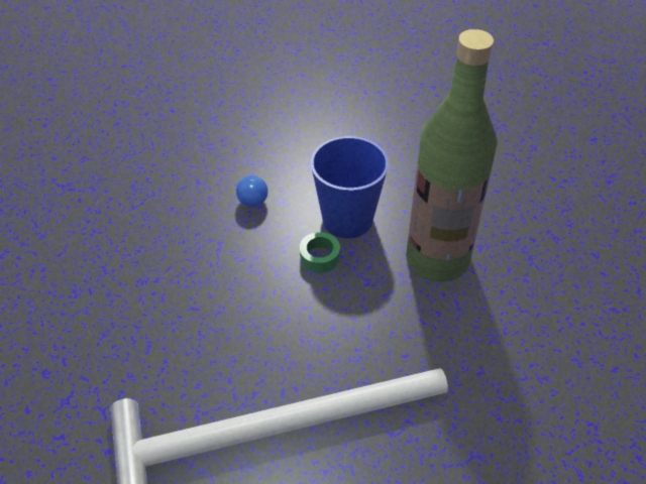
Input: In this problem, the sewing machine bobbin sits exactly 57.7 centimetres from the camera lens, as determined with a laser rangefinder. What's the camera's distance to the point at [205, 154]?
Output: 101.1 centimetres
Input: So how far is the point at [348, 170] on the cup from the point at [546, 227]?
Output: 25.2 centimetres
